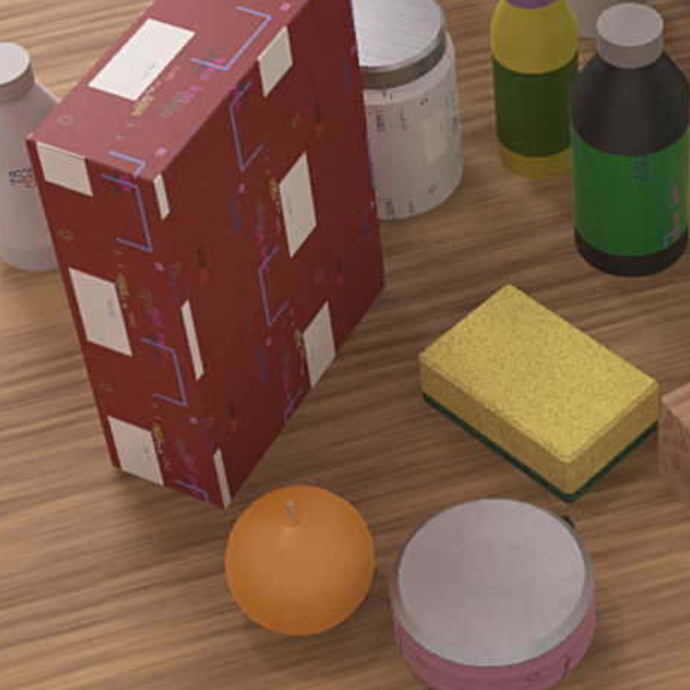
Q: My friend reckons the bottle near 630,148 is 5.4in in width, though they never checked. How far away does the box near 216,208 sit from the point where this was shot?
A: The box near 216,208 sits about 35.7in away.
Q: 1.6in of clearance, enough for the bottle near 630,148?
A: No.
